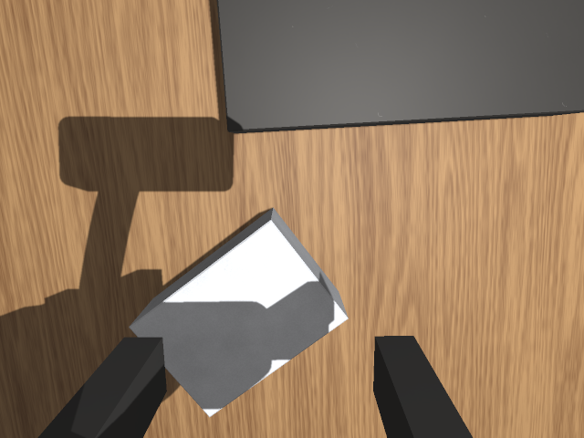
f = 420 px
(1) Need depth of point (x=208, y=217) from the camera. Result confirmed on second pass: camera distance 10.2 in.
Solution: 10.2 in, as you mentioned.
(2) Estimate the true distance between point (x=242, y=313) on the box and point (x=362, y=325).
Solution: I get 3.6 in.
